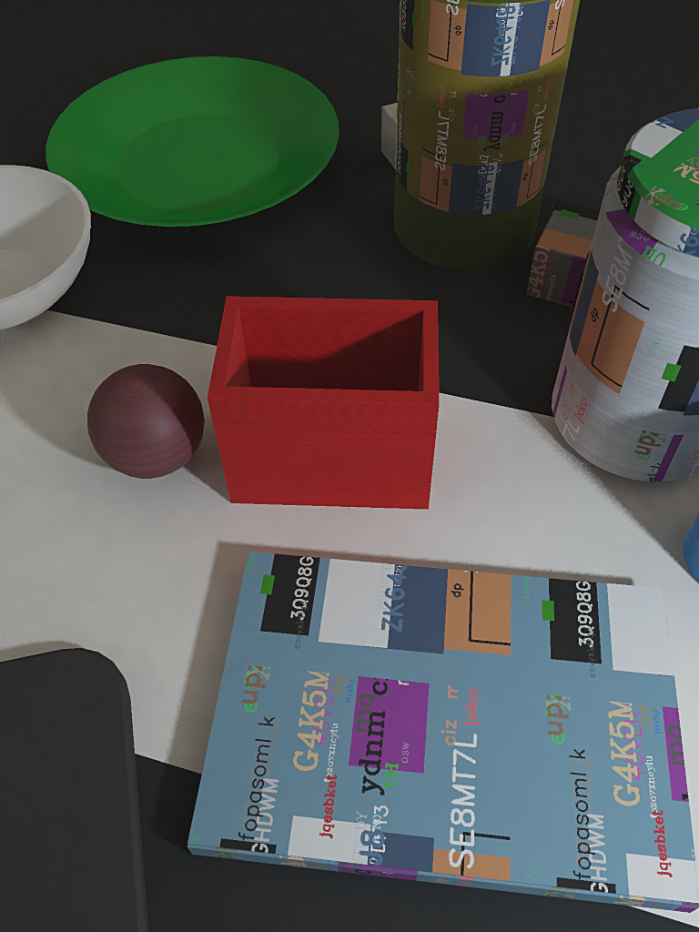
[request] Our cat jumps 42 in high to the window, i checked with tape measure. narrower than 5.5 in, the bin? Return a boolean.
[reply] true
